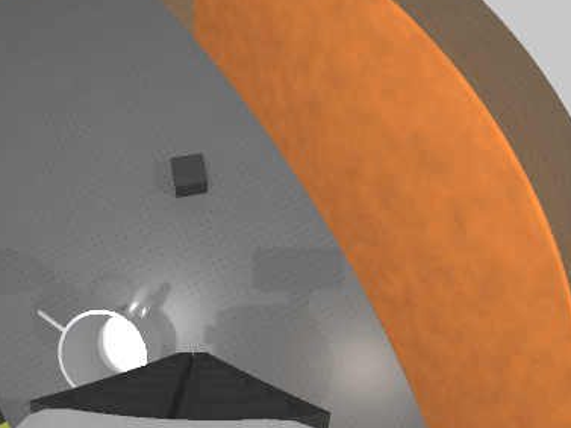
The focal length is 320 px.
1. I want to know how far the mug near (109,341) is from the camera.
Estimated at 30.5 centimetres.
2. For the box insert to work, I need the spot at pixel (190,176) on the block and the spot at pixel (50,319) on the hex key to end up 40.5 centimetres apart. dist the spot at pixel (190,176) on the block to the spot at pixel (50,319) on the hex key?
That's roughly 24.1 centimetres.
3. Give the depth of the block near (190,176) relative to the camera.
Looks like 35.3 centimetres.
